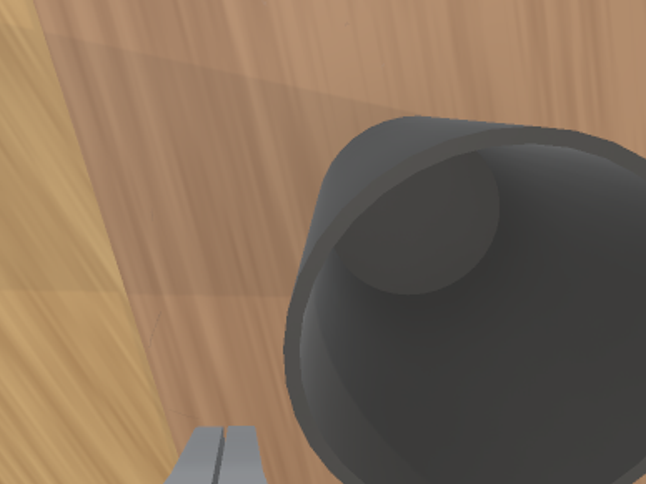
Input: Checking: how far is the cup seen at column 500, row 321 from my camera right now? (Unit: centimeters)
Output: Roughly 20.5 centimeters
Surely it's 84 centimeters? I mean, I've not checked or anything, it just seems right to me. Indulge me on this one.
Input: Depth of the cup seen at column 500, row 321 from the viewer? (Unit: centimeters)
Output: Roughly 20.5 centimeters
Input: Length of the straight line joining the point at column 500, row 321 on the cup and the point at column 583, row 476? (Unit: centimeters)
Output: Roughly 5.7 centimeters
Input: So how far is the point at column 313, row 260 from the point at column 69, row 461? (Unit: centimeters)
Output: Roughly 16.1 centimeters
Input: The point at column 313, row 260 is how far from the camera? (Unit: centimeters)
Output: Roughly 13 centimeters
